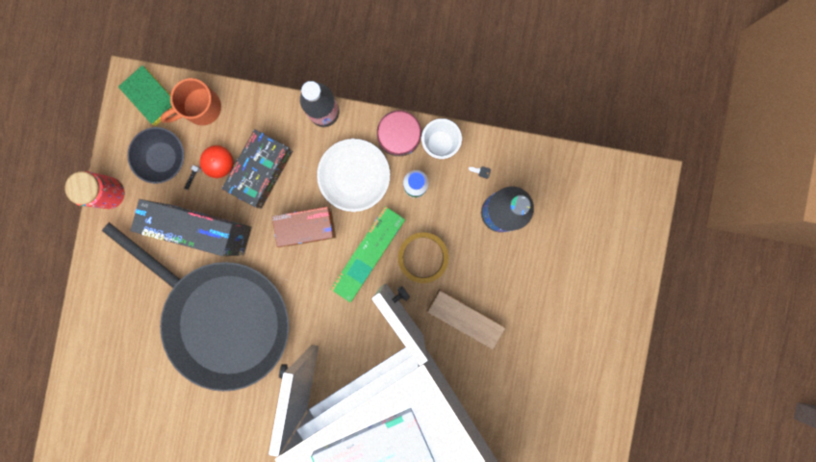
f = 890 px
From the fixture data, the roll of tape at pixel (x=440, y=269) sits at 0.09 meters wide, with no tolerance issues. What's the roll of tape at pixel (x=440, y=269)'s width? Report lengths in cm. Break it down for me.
True span = 9.0 cm (your figure)
Answer: 9.0 cm
